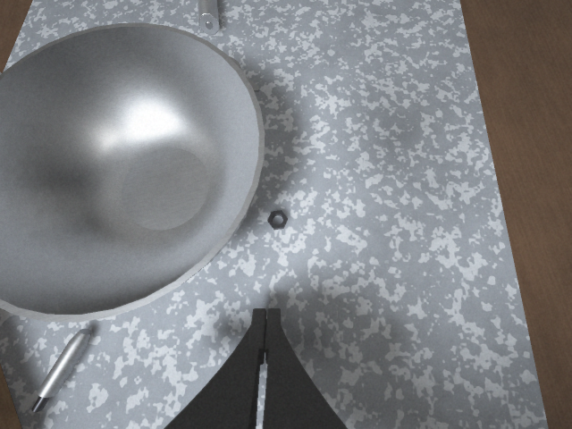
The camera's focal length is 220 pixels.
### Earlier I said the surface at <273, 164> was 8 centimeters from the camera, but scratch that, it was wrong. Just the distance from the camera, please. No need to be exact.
18 centimeters

